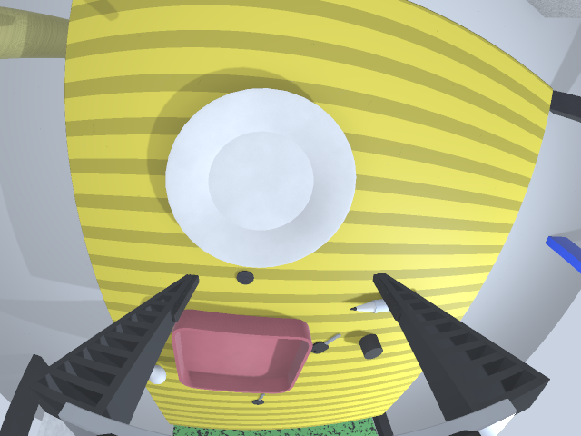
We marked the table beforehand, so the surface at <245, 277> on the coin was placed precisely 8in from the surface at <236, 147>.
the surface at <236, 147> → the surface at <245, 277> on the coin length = 8in
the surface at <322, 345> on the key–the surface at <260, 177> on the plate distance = 15.1in
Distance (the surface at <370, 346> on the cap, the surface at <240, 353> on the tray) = 10.8in
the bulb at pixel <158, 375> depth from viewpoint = 18.9in
